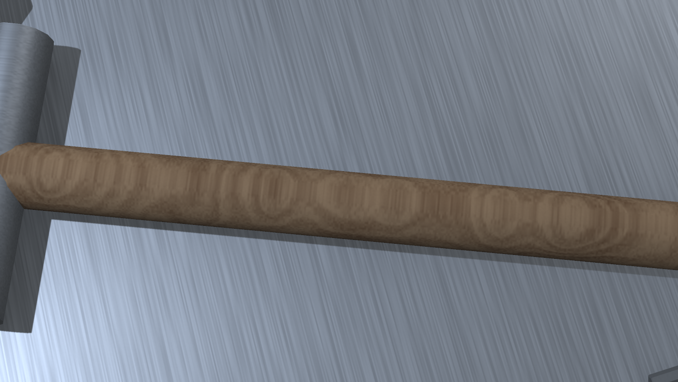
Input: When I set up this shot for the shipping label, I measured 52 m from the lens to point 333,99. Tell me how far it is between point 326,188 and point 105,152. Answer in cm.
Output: ~8.3 centimetres
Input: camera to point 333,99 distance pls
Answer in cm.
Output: About 51.6 centimetres, going by the photo. Is 52 m a typo?
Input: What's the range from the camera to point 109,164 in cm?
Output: ~48.2 centimetres
